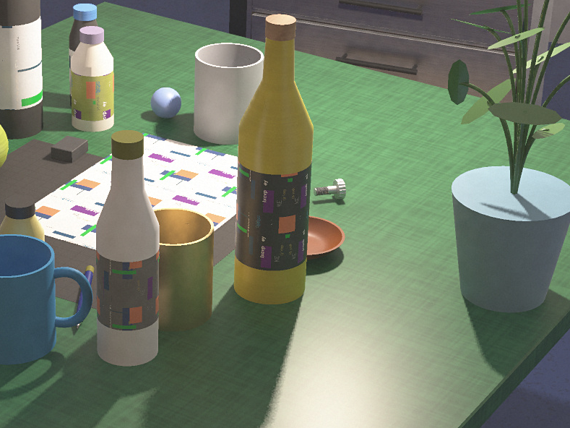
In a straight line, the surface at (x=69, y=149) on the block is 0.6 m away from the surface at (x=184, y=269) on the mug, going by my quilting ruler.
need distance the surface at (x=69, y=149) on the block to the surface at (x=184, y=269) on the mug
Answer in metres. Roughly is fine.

0.6 m

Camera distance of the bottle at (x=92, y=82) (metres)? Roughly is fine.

2.9 m

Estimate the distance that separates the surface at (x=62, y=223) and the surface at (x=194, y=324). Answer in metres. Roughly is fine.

0.4 m

